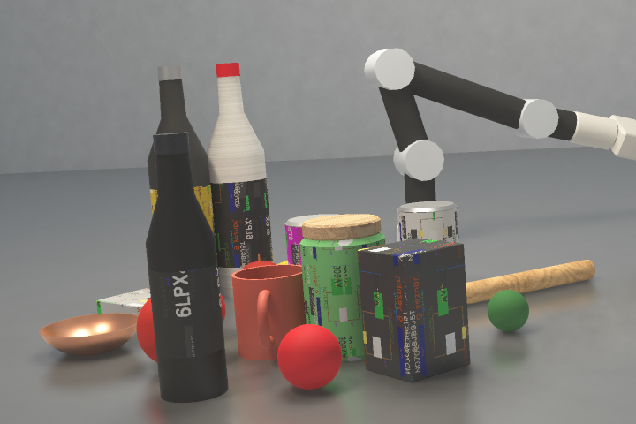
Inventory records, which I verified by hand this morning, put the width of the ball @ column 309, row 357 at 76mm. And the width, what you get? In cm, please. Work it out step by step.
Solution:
Physical span = 7.6 cm (as stated)
There's nothing to calculate: the width is 7.6 cm.
